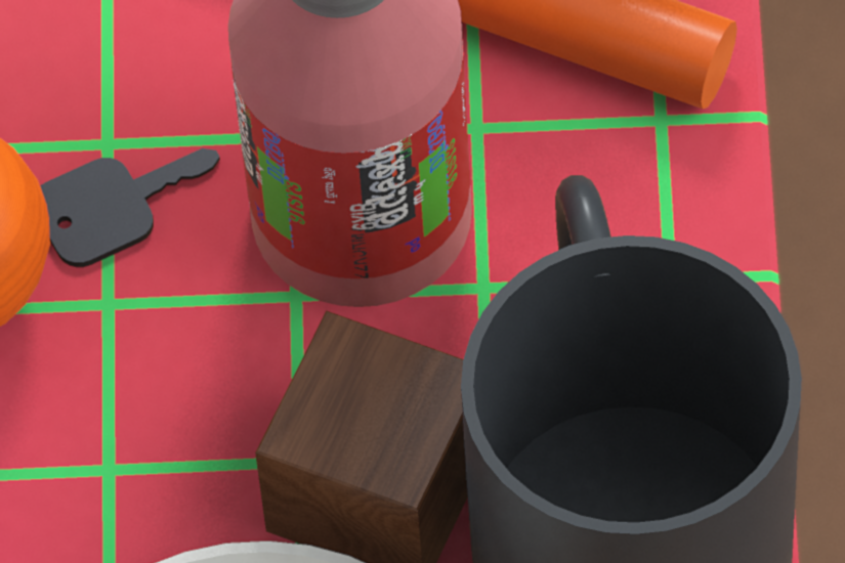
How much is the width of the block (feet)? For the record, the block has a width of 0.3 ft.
0.3 ft
